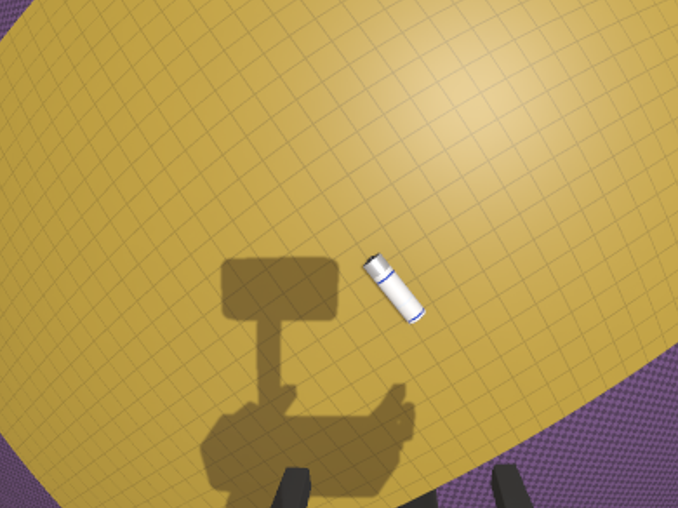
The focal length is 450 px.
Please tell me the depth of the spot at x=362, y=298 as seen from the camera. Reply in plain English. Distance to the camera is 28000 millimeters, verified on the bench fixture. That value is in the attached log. About 305 millimeters, going by the photo. Is 28000 millimeters a typo?
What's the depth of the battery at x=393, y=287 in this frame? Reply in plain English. That's 287 millimeters.
